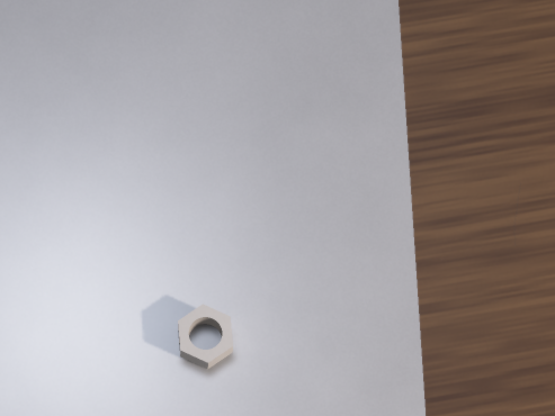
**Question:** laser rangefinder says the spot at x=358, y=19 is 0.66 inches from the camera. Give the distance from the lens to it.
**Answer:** Roughly 38 inches. The 0.66 inches figure must have the wrong number or unit.

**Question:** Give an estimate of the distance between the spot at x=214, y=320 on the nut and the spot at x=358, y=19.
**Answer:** 4.3 inches.

